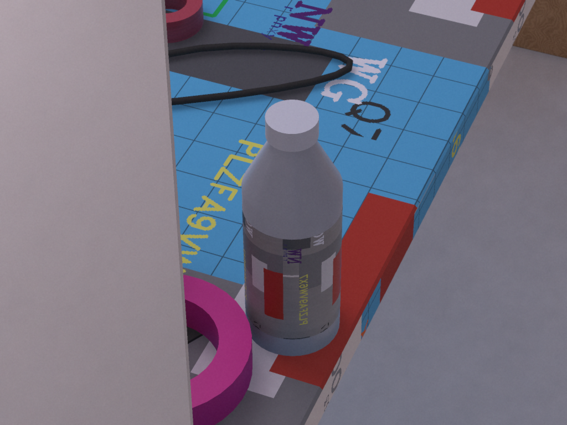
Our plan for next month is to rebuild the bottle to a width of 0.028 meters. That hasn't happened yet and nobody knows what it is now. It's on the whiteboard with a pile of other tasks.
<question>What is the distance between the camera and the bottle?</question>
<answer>0.941 meters</answer>
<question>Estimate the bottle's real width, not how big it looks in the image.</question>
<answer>0.058 meters</answer>
